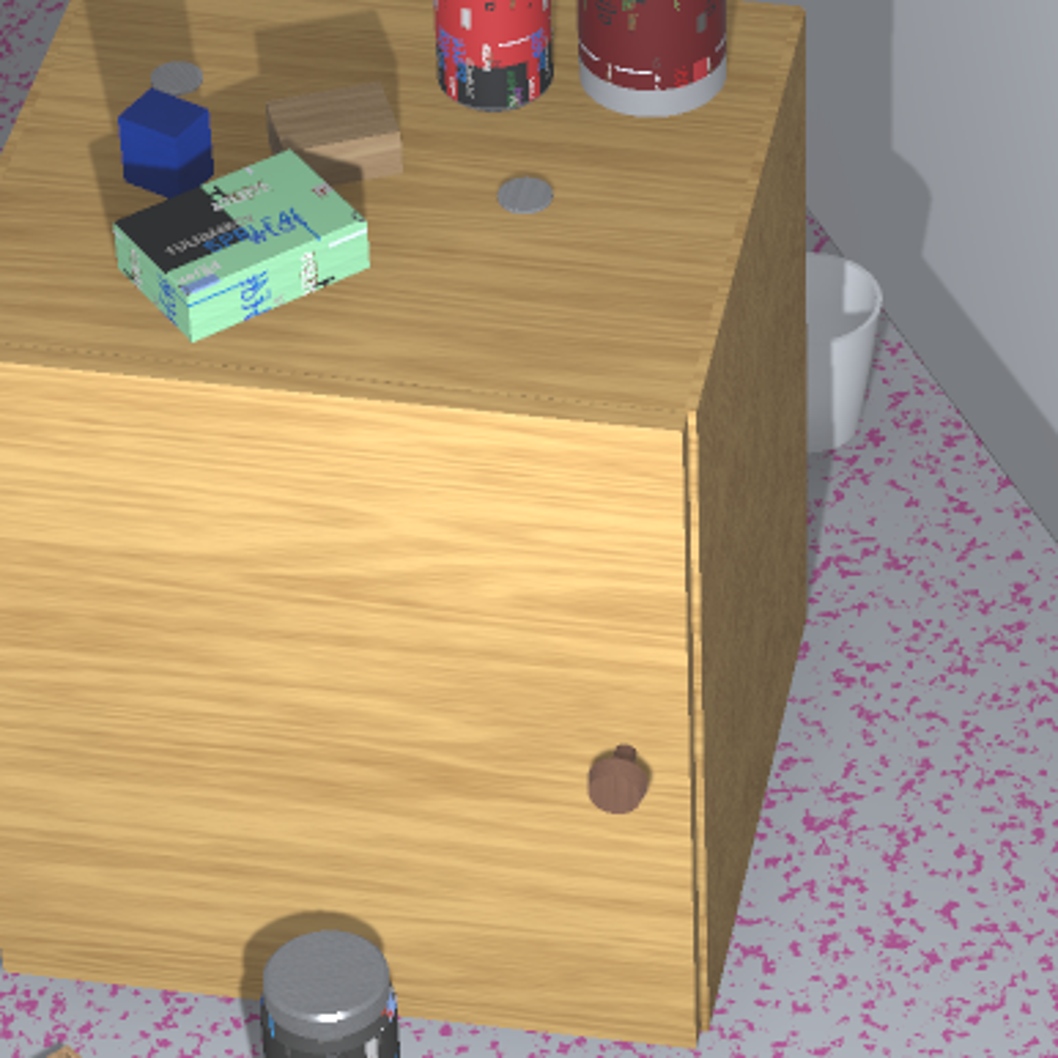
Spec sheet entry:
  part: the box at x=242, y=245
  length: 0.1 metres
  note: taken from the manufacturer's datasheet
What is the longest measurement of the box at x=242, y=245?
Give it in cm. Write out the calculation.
True span = 10.0 cm (from the question)
There's nothing to calculate: the length is 10.0 cm.
